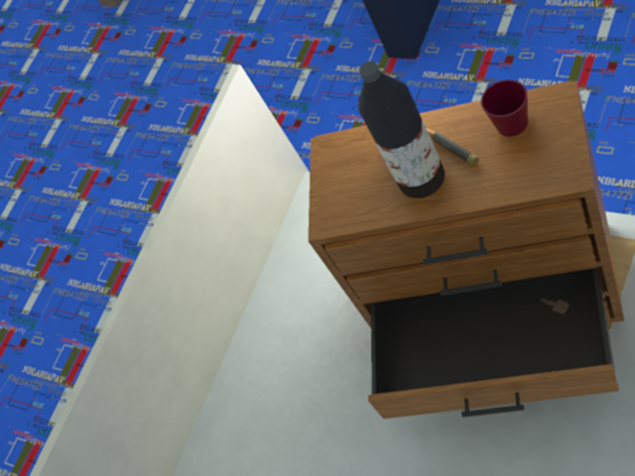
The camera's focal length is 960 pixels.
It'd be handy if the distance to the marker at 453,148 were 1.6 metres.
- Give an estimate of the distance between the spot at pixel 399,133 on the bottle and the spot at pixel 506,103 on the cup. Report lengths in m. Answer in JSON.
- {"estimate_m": 0.27}
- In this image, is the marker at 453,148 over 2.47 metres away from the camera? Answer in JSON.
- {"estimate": false}
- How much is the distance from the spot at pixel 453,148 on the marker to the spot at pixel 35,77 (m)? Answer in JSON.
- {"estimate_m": 3.03}
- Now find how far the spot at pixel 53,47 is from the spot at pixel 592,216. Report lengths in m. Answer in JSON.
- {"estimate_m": 3.28}
